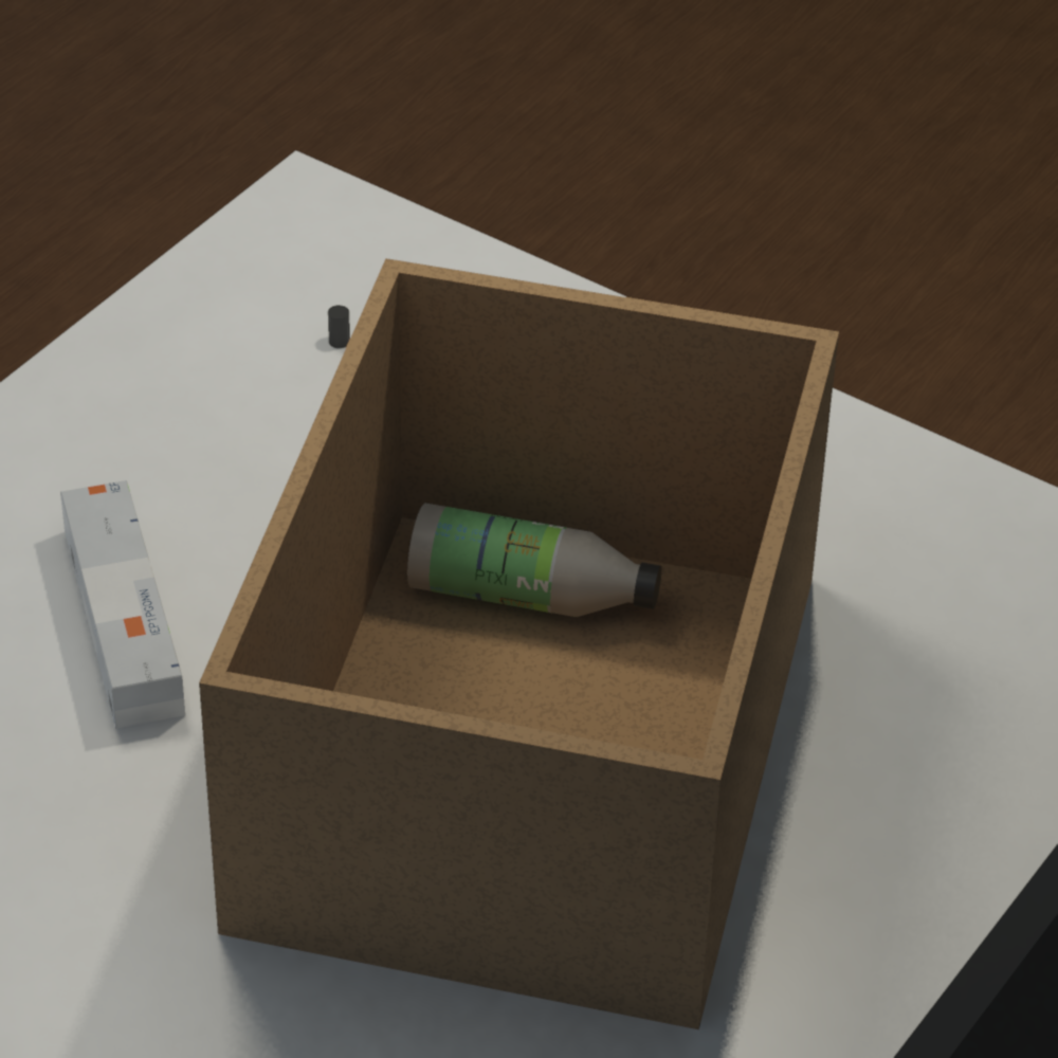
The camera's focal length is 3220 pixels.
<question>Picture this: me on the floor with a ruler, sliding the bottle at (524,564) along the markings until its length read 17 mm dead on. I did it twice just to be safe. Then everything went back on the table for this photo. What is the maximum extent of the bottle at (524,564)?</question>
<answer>Roughly 17 centimetres. The 17 mm figure must have the wrong number or unit.</answer>
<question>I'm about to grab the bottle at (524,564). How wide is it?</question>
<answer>6 centimetres</answer>
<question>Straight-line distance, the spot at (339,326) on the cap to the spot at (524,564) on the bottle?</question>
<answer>32 centimetres</answer>
